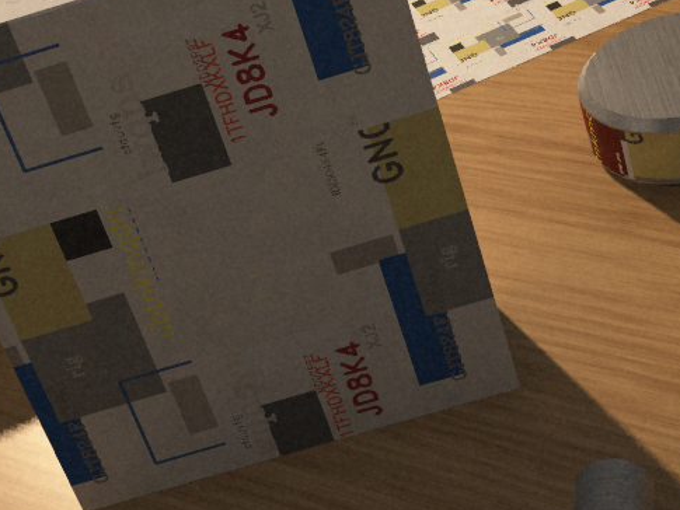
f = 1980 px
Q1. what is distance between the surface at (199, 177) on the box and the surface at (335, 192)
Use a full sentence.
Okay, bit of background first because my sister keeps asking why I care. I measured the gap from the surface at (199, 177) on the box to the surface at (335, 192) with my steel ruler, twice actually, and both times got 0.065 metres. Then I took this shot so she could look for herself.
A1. The straight-line distance between the surface at (199, 177) on the box and the surface at (335, 192) is 0.065 metres.

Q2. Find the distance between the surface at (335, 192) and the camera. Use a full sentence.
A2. The surface at (335, 192) sits 0.931 metres from the camera.

